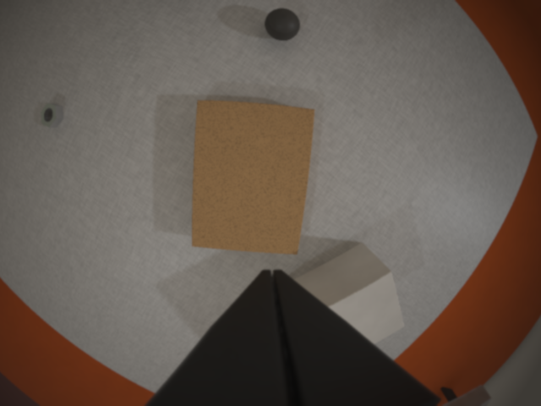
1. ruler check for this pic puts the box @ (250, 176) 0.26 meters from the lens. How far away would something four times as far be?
Going by the figure you gave, it's 1.04 meters.
